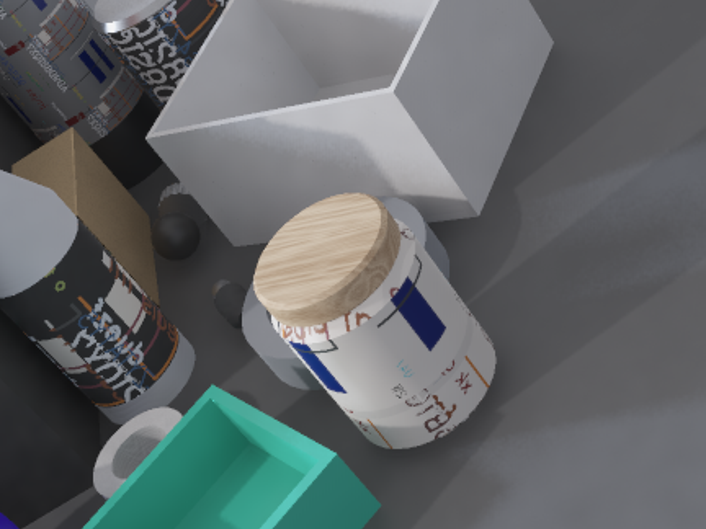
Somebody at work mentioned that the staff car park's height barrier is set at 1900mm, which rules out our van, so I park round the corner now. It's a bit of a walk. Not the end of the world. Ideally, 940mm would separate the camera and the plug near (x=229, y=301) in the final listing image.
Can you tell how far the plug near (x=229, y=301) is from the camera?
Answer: 824mm
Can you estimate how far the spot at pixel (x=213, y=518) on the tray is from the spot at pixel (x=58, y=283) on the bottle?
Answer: 137mm
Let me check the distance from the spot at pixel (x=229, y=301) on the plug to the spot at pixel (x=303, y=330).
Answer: 171mm
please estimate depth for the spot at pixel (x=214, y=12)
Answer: 920mm
